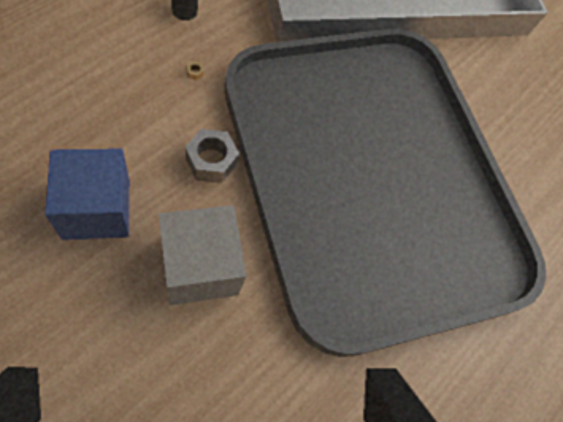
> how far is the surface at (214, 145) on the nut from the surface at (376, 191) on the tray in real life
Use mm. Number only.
97
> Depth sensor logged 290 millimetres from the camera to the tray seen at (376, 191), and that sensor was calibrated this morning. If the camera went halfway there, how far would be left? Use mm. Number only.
145
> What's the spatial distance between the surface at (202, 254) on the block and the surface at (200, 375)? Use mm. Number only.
61
